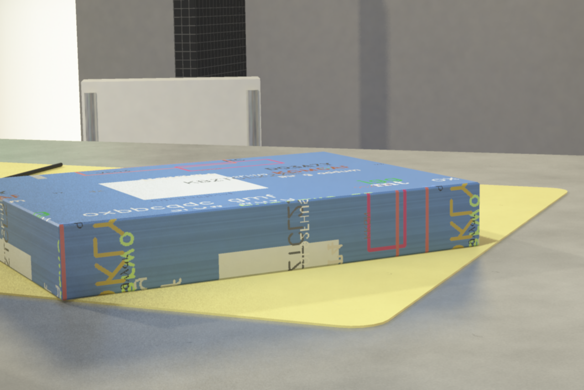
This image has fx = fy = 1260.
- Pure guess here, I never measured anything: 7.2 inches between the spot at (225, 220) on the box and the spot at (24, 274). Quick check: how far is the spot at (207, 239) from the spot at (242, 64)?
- 134.5 inches
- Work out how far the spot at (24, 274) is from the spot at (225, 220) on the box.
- 3.7 inches
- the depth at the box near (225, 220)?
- 21.7 inches
